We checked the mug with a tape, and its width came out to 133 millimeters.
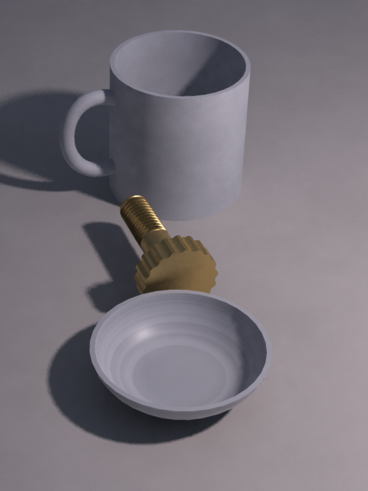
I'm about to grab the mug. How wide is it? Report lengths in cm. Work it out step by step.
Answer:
Physical size = 13.3 cm (your figure)
There's nothing to calculate: the width is 13.3 cm.
